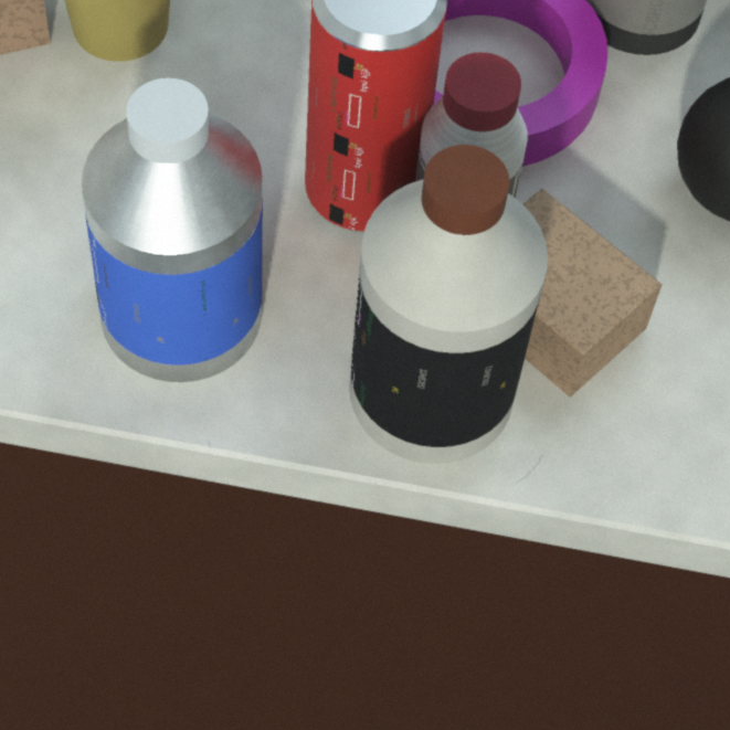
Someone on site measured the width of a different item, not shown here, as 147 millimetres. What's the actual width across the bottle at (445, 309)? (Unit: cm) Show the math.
Depth ≈ 66.6 cm
Endpoints: (358, 282), (533, 325)
Apparent span = √((533 - 358)² + (325 - 282)²) = 180 px
Focal length ≈ 1790 px
Real span = depth × apparent span / focal length = 66.6 × 180 / 1790 = 6.7 cm
